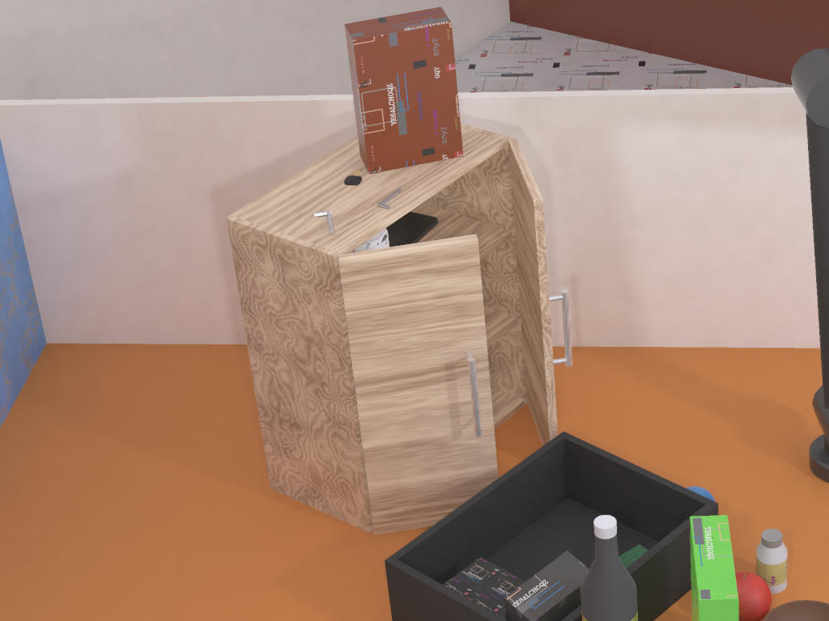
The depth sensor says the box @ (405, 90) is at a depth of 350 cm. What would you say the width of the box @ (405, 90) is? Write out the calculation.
Depth = 350.0 cm (your figure)
Edge pixels: (353, 96), (456, 84)
Span in the image = sqrt((456 - 353)**2 + (96 - 84)**2) = 104 px
Focal length ~ 1980 px
Physical span = depth * span in the image / focal length = 350.0 * 104 / 1980 = 18.4 cm
